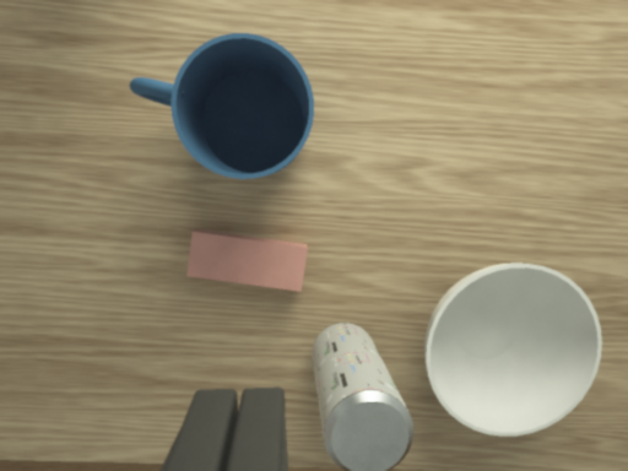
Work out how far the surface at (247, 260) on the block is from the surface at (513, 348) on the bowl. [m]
0.24m
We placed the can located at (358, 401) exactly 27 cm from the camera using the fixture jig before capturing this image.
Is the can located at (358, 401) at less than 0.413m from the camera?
yep
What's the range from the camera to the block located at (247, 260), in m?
0.37m
